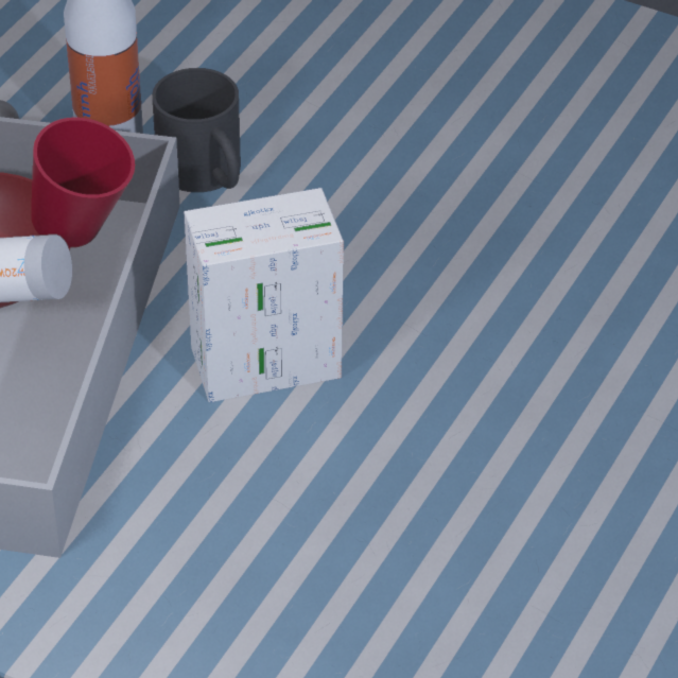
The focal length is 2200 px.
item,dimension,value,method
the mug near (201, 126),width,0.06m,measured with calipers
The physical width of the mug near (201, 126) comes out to 0.06m.
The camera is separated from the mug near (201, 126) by 1.54m.
